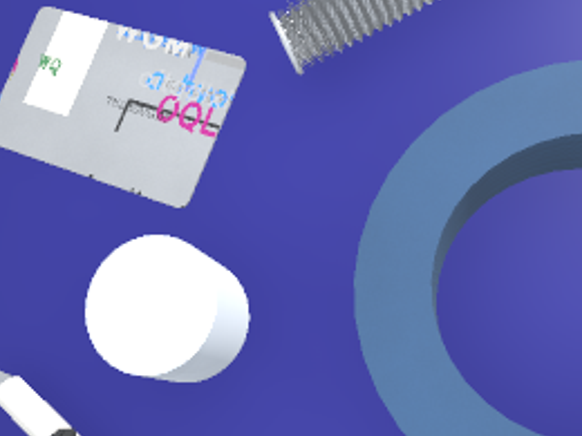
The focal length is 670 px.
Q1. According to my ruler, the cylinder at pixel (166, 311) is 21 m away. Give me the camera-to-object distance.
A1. That 21 m doesn't fit this picture. I'd estimate 0.179 m.

